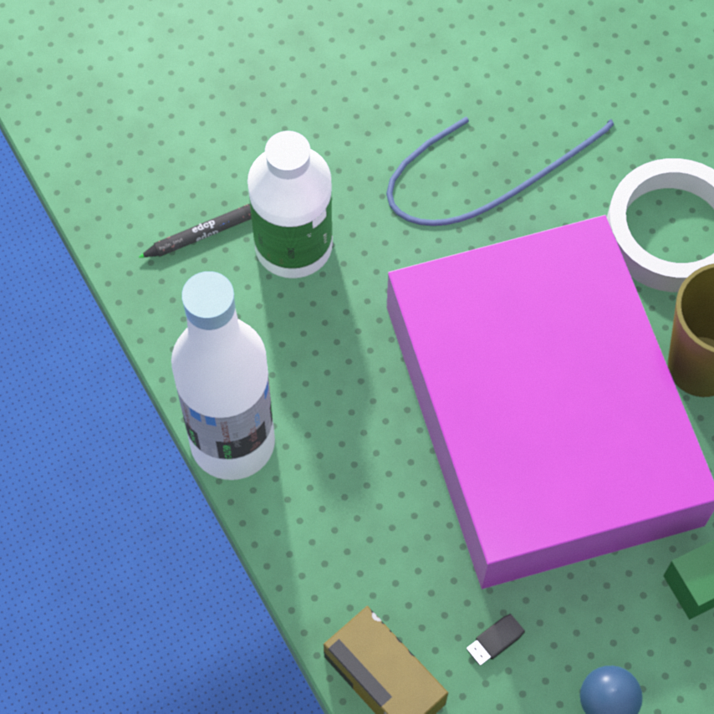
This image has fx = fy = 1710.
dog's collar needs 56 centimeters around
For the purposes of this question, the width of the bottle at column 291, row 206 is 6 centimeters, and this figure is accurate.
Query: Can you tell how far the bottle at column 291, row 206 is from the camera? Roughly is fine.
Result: The camera is 125 centimeters from the bottle at column 291, row 206.
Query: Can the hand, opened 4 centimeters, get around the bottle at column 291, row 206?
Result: No.
